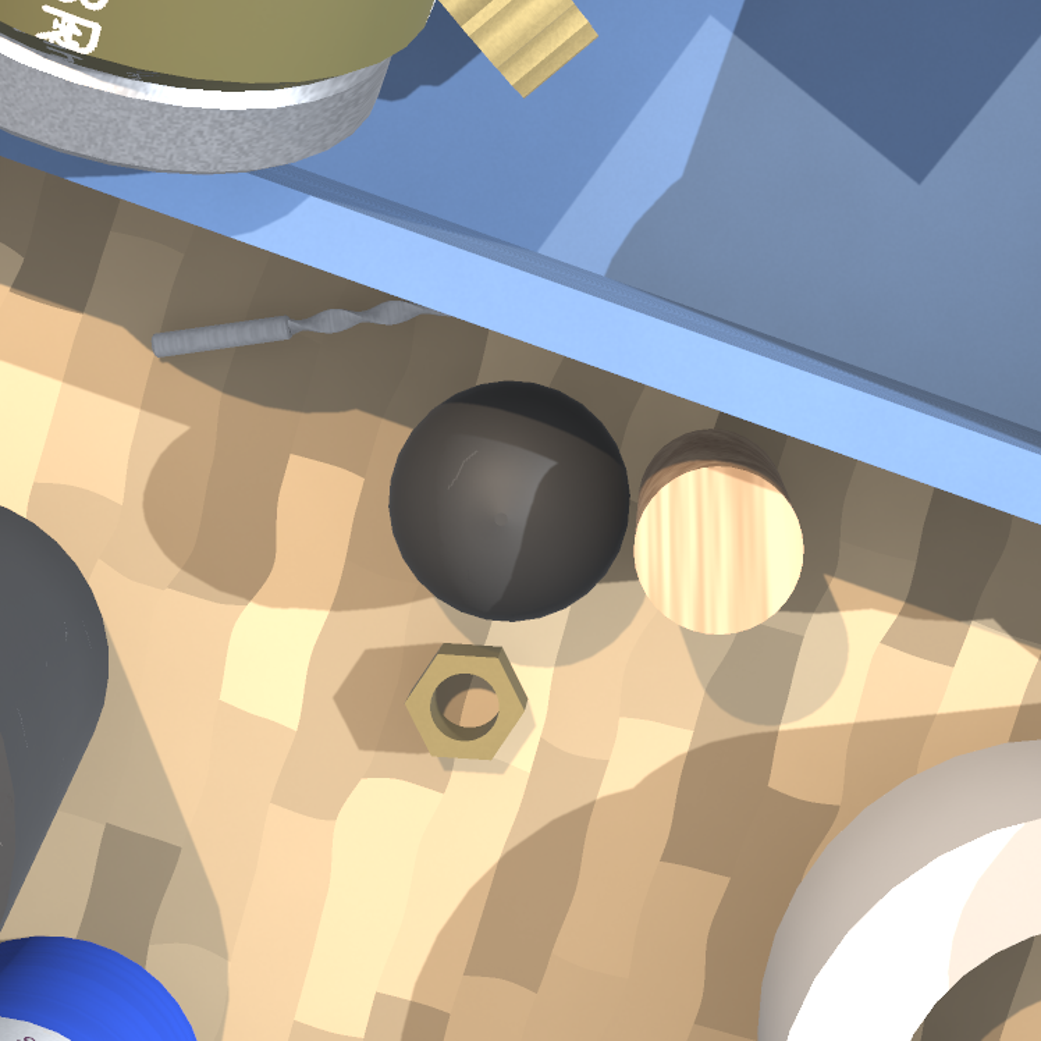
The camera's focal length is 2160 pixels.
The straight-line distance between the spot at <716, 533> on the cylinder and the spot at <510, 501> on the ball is 3.7 cm.
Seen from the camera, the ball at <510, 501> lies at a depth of 36.3 cm.
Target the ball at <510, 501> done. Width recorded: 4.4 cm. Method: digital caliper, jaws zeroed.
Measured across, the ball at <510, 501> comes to 4.4 cm.
